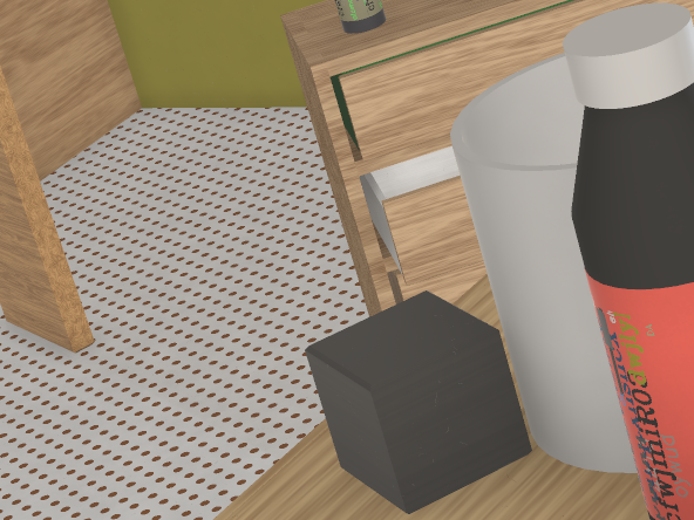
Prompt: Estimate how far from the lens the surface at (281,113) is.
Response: 4.849 meters.

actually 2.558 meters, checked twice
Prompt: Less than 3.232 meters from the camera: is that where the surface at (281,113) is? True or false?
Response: True.

